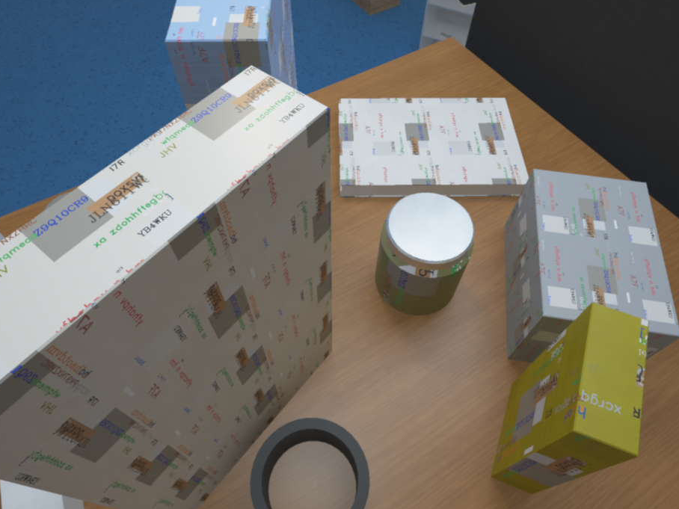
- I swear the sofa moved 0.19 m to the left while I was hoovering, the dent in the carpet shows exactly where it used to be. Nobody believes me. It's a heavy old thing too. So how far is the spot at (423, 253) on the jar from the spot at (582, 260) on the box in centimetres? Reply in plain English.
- Around 14.1 centimetres, point to point.
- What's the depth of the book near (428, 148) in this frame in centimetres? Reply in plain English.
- Close to 60.8 centimetres.
